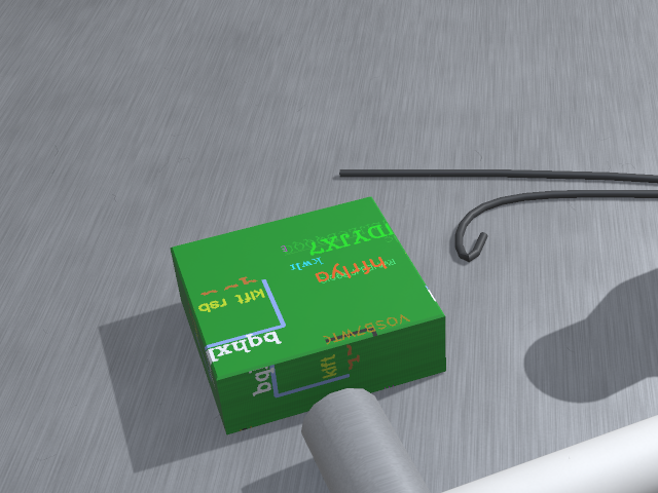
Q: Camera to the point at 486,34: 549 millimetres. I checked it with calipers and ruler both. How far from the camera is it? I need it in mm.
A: 549 millimetres
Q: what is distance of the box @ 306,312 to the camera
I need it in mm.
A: About 363 millimetres
